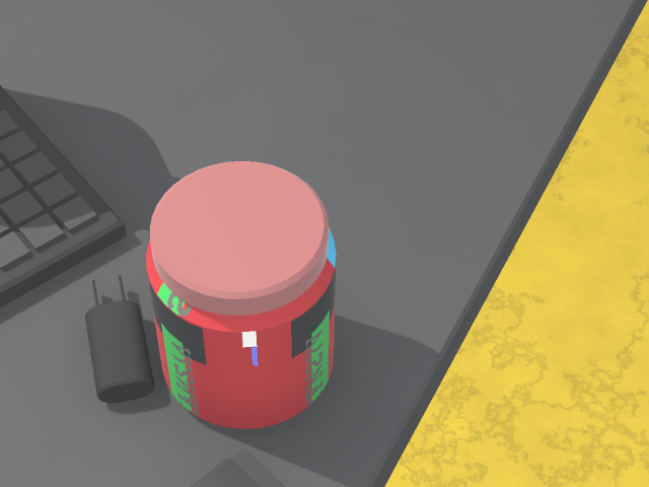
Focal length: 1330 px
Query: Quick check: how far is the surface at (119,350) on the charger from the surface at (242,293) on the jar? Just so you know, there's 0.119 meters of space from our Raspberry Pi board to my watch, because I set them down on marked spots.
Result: 0.108 meters
